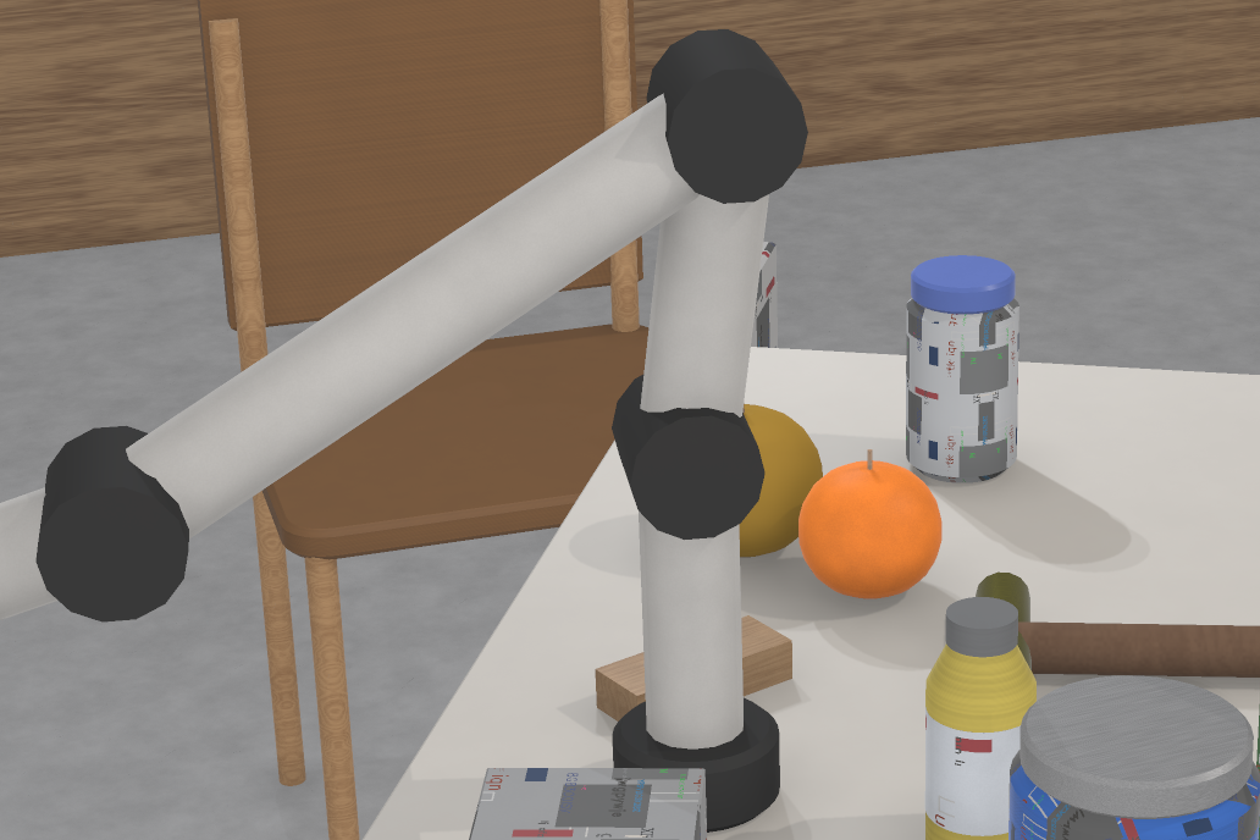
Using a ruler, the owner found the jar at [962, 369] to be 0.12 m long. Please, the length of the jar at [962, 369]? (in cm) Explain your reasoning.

Physical size ≈ 12.0 cm (as stated)
There's nothing to calculate: the length is 12.0 cm.
